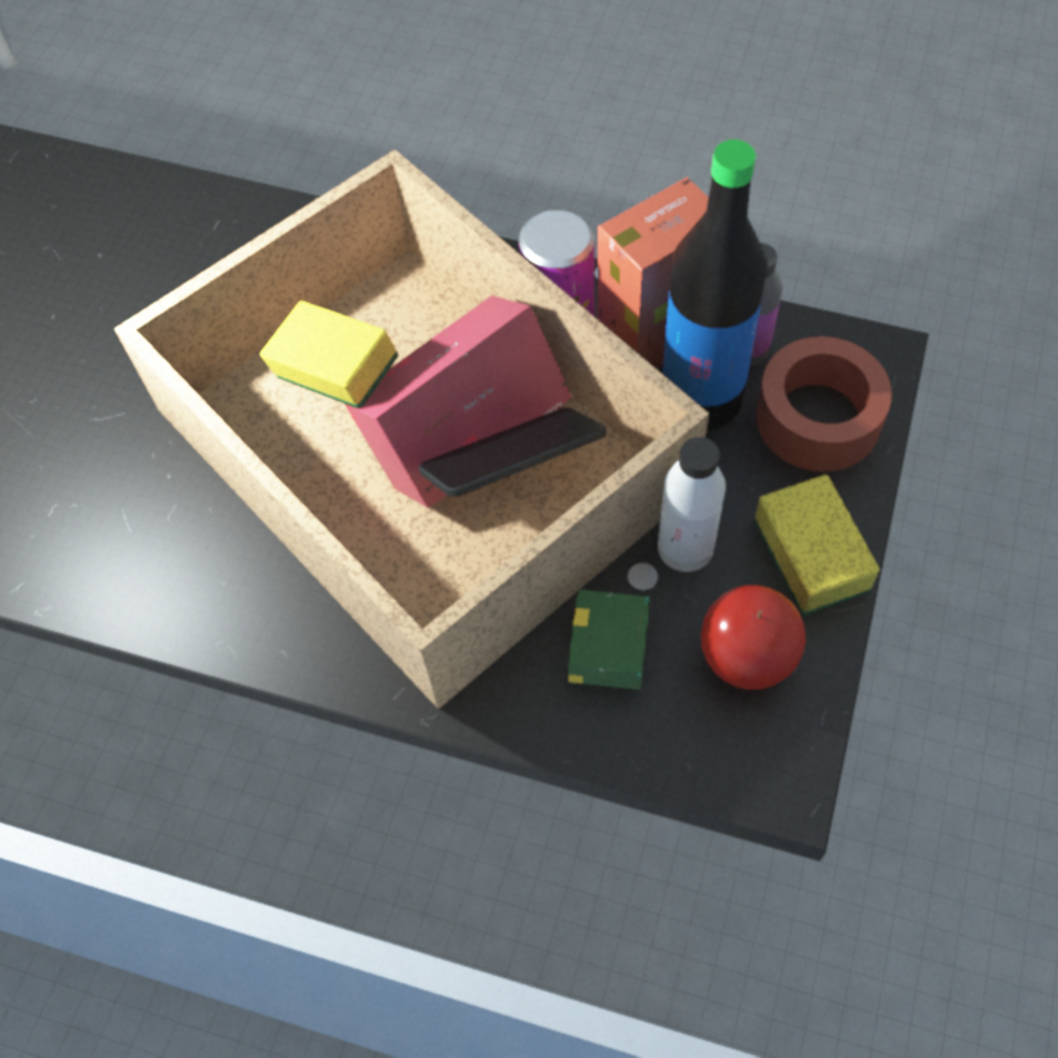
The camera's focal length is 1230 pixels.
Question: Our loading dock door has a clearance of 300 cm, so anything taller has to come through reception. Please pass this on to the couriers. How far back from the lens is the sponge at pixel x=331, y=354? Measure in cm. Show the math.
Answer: Real size ≈ 6.8 cm
Opposite edges: (315, 391), (343, 317)
Size in the image = √((343 - 315)² + (391 - 317)²) = 79 px
Distance = focal length × real size / size in the image = 1230 × 6.8 / 79 = 105.9 cm
